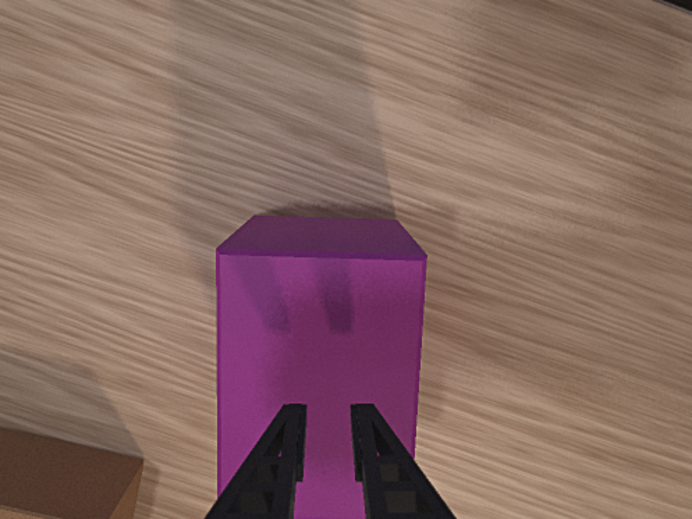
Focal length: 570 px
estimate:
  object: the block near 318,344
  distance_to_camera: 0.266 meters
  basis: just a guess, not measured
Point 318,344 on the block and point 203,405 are 0.097 meters apart.
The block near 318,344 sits 0.14 meters from the camera.
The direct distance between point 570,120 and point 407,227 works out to 0.067 meters.
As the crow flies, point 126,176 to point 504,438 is 0.172 meters.
